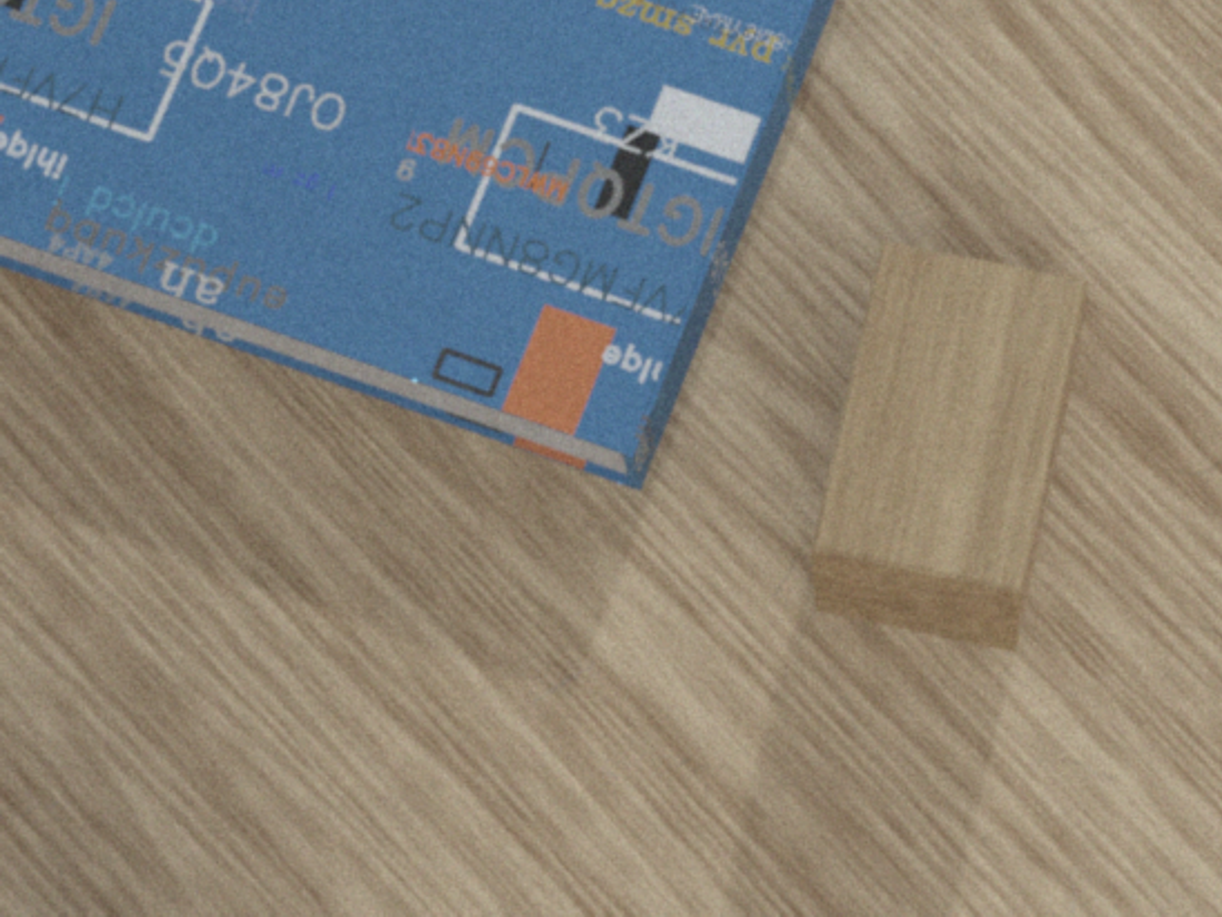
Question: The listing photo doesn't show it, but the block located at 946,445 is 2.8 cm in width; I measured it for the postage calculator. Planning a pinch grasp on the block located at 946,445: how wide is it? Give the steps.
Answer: True span = 2.8 cm (your figure)
Answer: 2.8 cm
